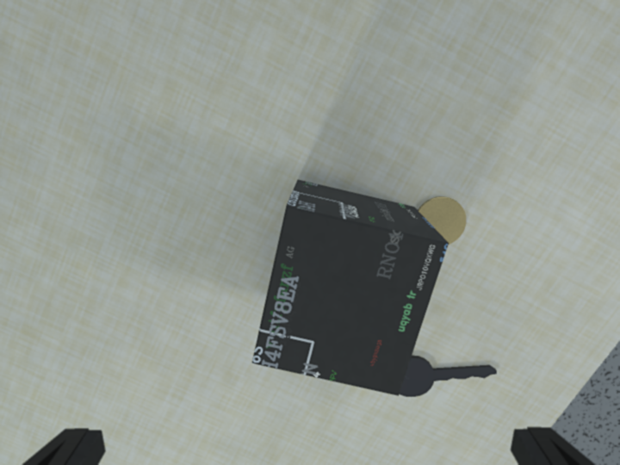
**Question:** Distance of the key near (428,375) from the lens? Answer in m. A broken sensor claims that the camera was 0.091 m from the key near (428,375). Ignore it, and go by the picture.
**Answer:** In camera coordinates, the key near (428,375) has a depth of 0.231 m.

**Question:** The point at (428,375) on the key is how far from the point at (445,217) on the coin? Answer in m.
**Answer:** The point at (445,217) on the coin and the point at (428,375) on the key are 0.086 m apart.

